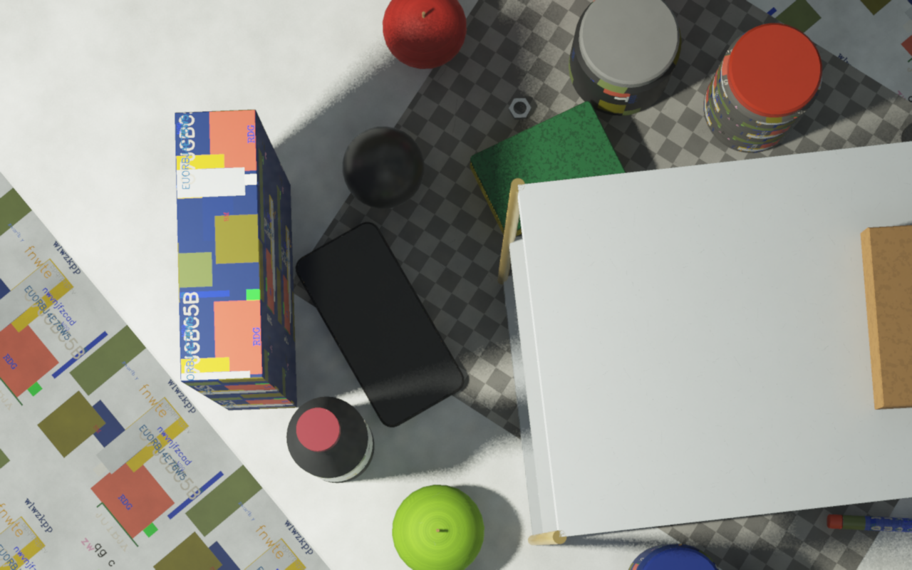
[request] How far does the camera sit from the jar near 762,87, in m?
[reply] 1.52 m
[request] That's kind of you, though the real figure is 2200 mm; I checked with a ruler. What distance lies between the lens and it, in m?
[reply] 2.2 m
